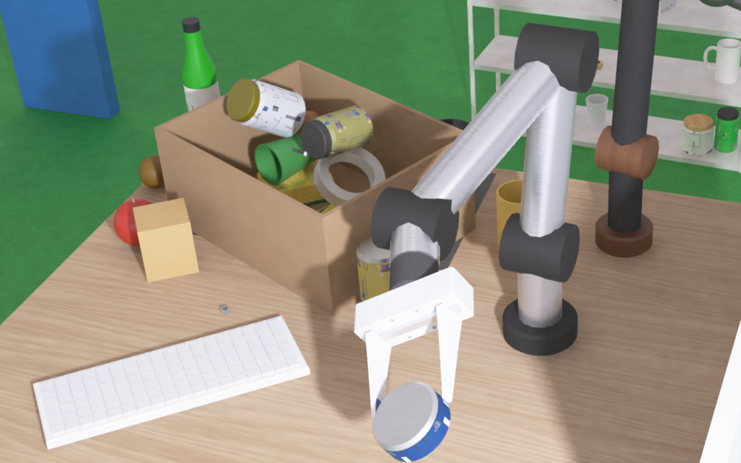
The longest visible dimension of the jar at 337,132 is 11 cm.
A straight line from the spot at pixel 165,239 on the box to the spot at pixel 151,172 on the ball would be 26 cm long.
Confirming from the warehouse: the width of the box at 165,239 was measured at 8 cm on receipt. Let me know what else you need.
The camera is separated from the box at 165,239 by 203 cm.
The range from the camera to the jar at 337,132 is 207 cm.
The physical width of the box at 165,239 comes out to 8 cm.
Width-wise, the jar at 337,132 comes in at 6 cm.
